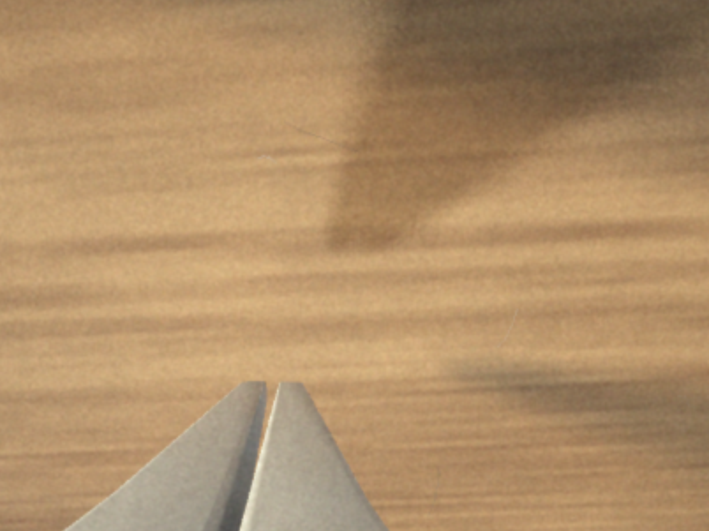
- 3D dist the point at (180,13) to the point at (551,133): 0.07 metres
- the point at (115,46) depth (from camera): 0.12 metres
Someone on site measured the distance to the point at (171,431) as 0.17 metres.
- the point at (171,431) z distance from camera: 0.17 metres
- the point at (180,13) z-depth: 0.12 metres
